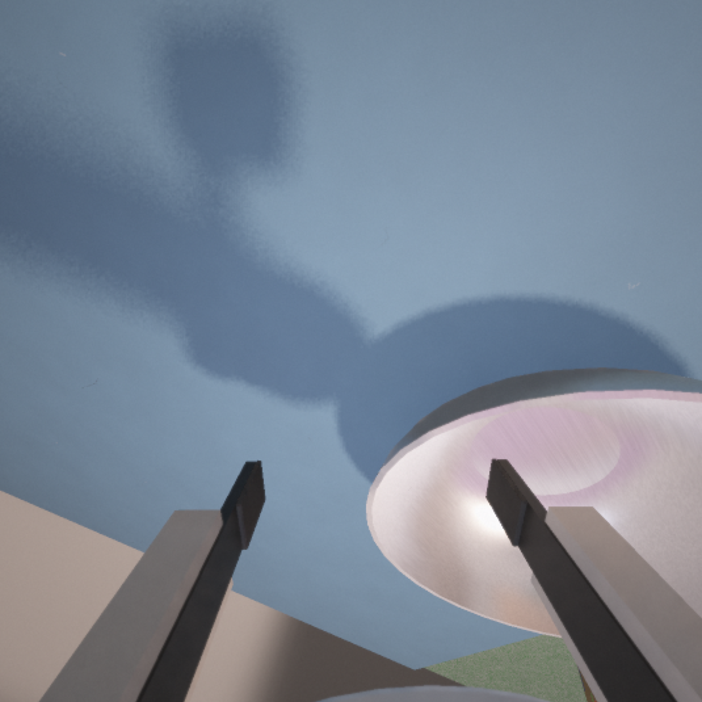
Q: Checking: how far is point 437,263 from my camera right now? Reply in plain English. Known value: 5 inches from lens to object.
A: The camera sees point 437,263 at a depth of 5 inches.
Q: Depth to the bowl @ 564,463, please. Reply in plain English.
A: Along the camera's viewing axis, the bowl @ 564,463 is 6.5 inches out.
